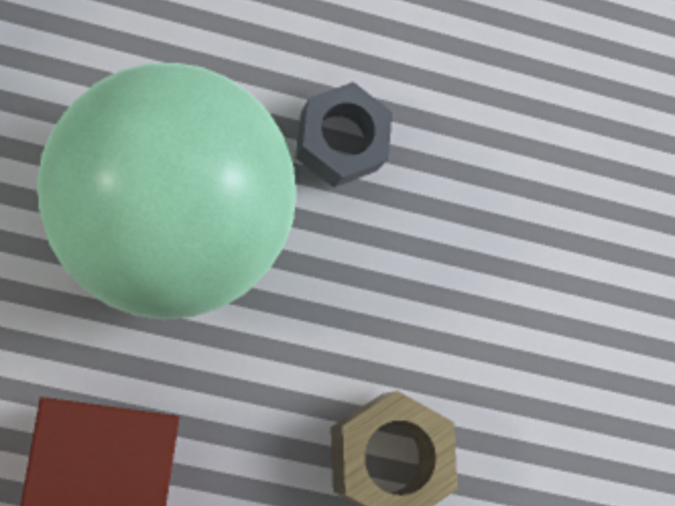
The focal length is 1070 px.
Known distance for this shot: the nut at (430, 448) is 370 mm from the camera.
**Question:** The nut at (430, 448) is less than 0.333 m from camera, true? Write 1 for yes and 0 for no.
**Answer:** 0

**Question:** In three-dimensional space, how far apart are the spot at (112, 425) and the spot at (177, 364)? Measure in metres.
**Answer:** 0.066 m

